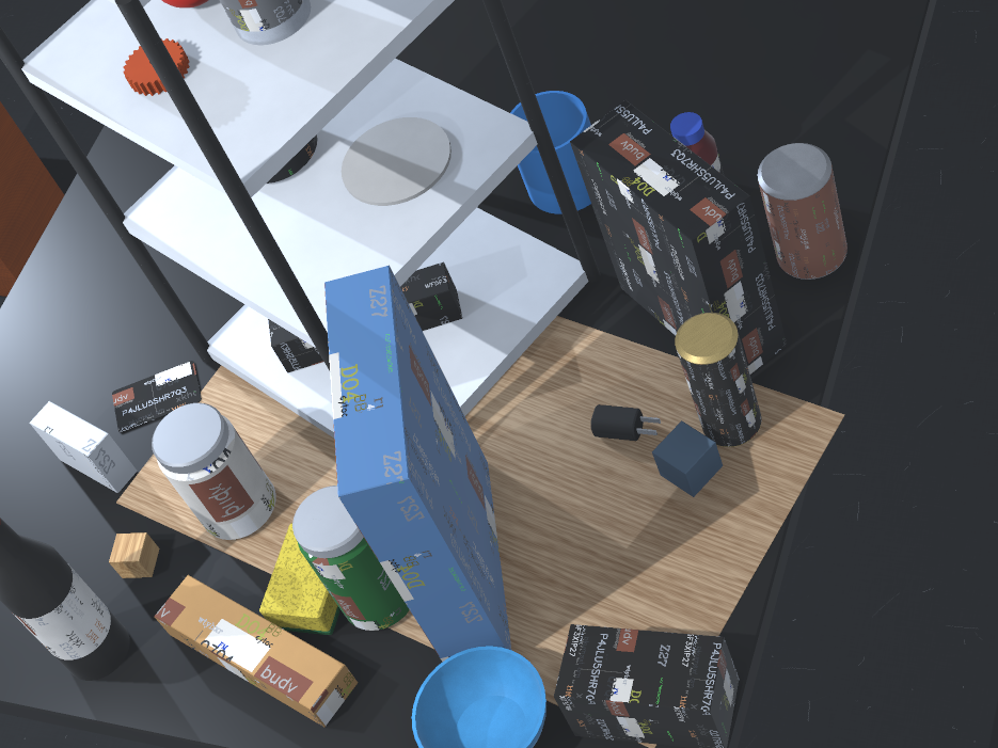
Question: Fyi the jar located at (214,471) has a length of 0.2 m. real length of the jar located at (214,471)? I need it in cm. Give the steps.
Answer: True size ≈ 20.0 cm, as given
So the length is 20.0 cm.
